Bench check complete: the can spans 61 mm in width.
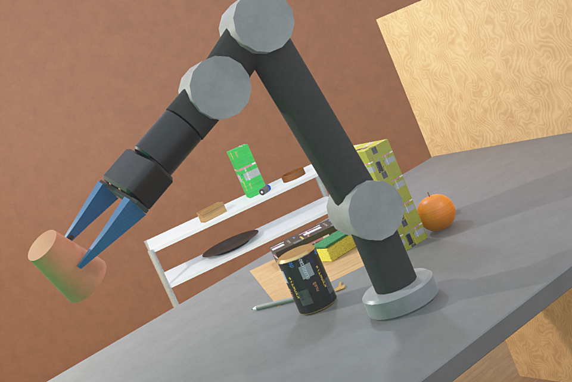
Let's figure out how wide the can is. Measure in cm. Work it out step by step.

True size: about 6.1 cm (given)
So the width is 6.1 cm.
